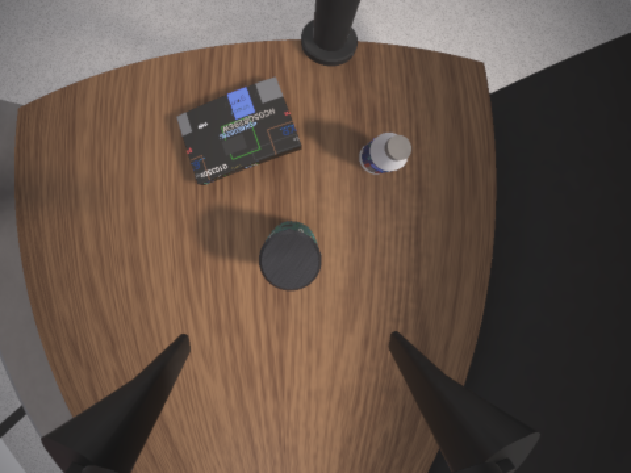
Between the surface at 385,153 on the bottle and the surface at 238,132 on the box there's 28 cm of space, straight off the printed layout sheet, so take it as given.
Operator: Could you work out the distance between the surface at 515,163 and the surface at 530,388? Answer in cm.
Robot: 68.6
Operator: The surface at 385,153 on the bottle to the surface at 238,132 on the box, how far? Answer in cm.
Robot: 28
